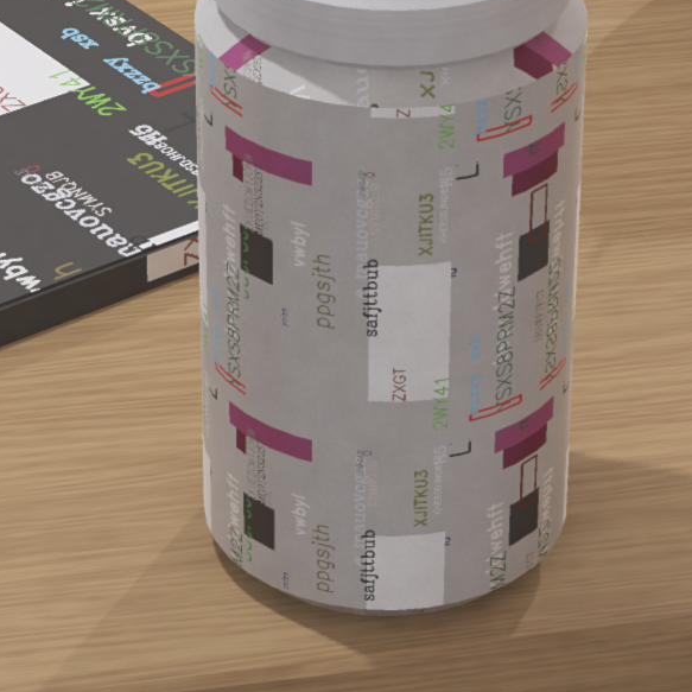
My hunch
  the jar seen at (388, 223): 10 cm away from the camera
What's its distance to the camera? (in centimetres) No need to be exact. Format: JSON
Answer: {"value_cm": 65}
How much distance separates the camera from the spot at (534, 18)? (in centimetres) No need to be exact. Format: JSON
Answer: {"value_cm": 65}
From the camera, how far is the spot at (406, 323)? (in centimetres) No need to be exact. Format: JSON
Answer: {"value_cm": 66}
